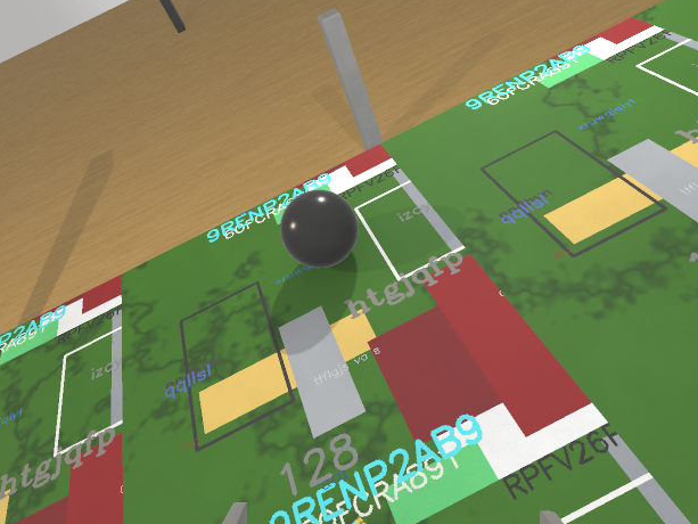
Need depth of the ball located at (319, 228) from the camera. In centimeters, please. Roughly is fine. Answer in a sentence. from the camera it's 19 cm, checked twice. That's 19 cm.
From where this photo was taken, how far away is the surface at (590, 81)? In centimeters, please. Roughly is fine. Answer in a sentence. That's 24 cm.
